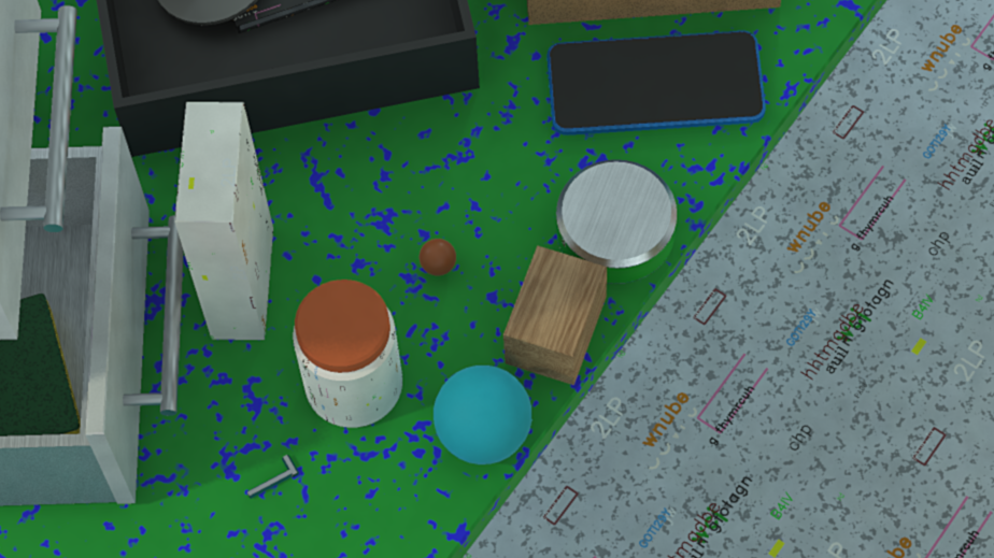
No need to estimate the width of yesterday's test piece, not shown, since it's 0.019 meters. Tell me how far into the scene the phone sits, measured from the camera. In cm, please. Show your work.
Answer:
Physical span ≈ 15.5 cm
Opposite edges: (550, 89), (760, 75)
Span in the image = √((760 − 550)² + (89 − 75)²) = 210 px
Focal length ≈ 2550 px
Distance = focal length × physical span / span in the image = 2550 × 15.5 / 210 = 188.2 cm
